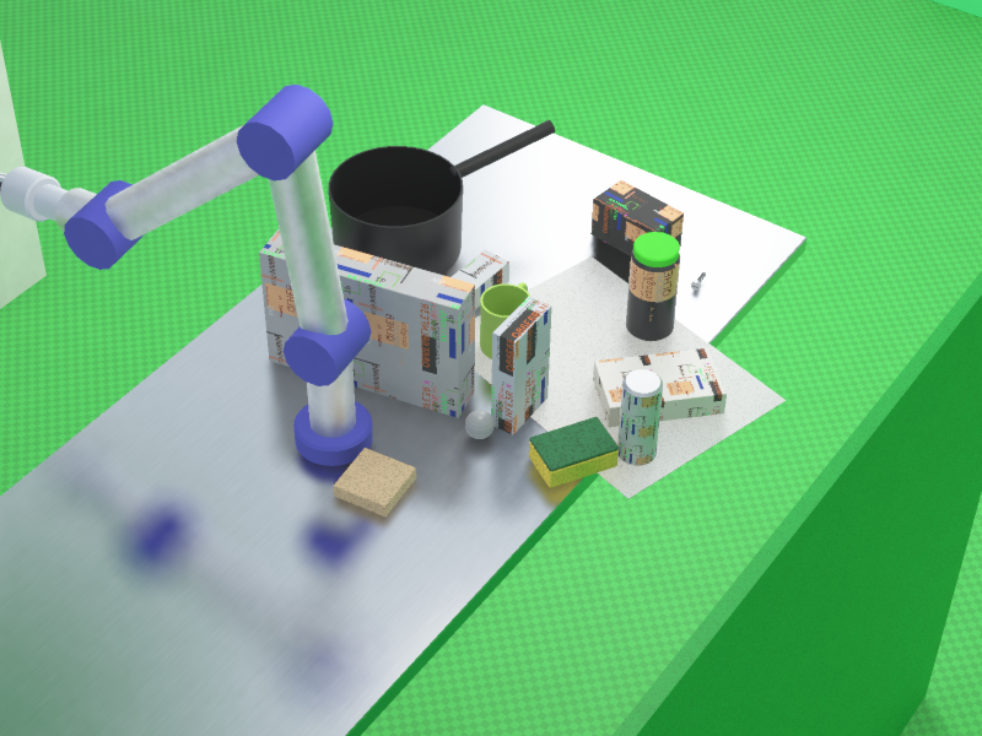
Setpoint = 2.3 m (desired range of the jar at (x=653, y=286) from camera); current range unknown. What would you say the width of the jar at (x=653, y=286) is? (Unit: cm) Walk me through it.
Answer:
Depth ≈ 262.6 cm
Edge pixels: (629, 284), (677, 288)
Apparent size = √((677 − 629)² + (288 − 284)²) = 48 px
Focal length ≈ 1870 px
Actual size = depth × apparent size / focal length = 262.6 × 48 / 1870 = 6.7 cm
